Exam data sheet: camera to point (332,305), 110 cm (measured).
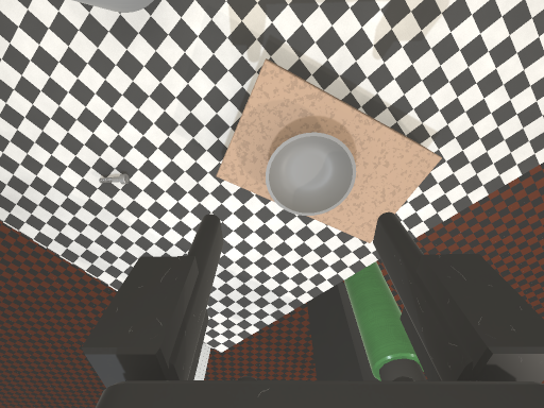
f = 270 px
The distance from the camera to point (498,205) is 102.6 cm.
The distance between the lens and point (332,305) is 110 cm.
